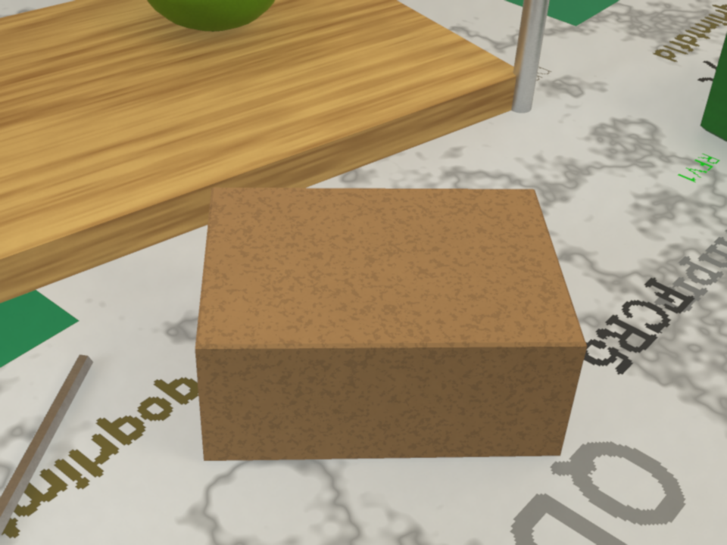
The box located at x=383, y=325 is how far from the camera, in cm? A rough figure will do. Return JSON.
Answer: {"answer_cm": 25}
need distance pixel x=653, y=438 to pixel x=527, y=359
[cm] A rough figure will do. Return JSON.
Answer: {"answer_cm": 6}
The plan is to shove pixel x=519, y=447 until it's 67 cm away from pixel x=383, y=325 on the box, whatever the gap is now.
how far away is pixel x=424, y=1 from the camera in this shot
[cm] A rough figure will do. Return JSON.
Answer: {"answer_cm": 51}
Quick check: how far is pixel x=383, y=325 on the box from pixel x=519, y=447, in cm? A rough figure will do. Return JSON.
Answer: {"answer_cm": 5}
